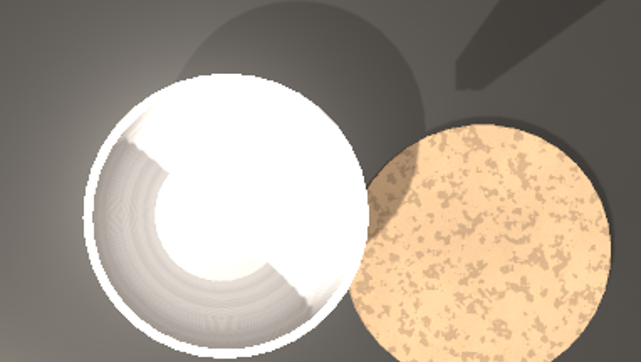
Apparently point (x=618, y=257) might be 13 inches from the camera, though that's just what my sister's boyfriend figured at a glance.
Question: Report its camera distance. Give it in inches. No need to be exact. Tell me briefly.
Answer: Estimated at 11 inches.

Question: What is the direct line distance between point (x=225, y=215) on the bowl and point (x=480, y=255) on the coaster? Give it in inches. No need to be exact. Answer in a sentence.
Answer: I get 4 inches.

